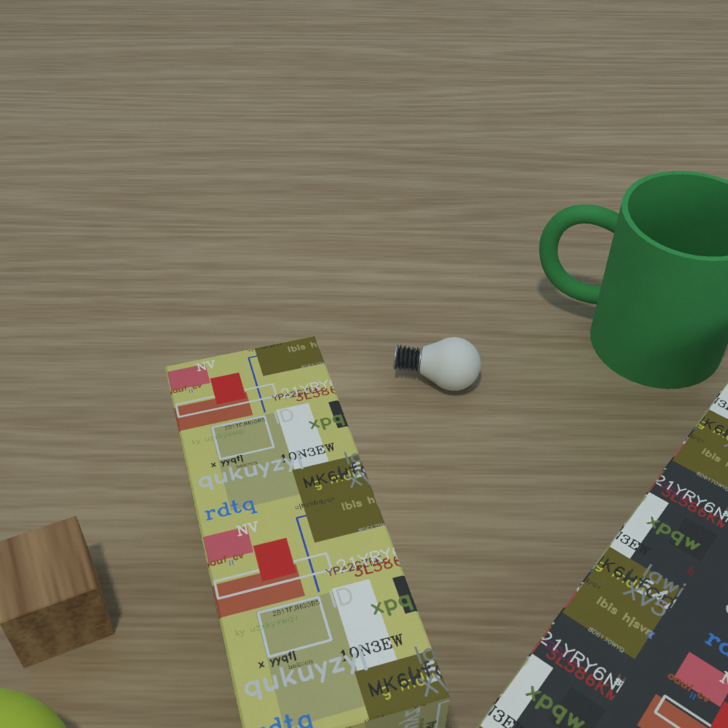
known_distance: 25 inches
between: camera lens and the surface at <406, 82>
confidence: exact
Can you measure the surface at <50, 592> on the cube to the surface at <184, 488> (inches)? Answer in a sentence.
It comes to 3.3 inches.
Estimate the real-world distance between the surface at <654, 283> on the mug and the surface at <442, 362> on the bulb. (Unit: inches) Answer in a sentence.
It comes to 3.8 inches.
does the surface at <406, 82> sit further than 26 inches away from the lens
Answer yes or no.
no
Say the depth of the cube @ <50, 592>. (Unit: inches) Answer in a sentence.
That's 13.1 inches.
